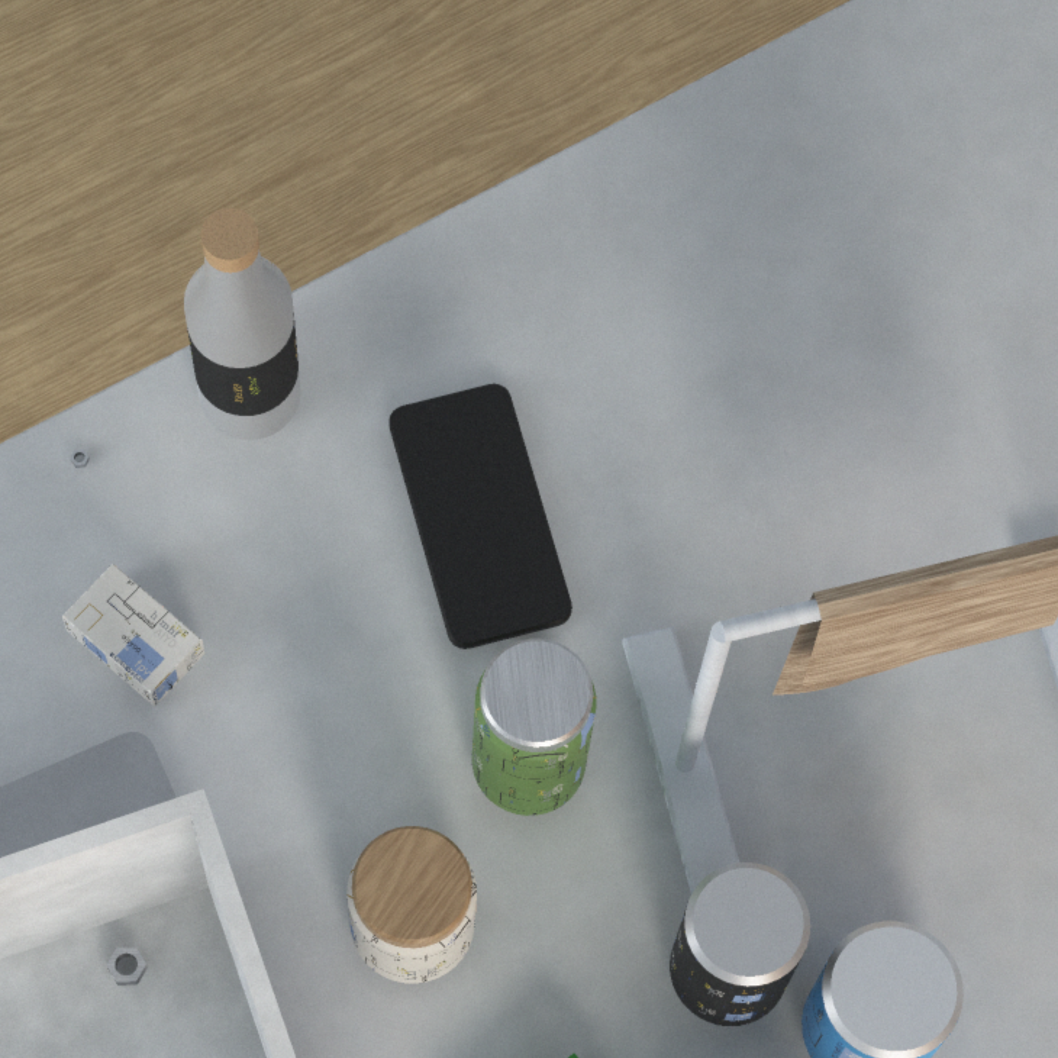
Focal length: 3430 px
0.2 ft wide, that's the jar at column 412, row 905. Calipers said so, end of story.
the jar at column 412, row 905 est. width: 0.2 ft.
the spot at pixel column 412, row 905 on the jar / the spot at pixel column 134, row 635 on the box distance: 0.7 ft.
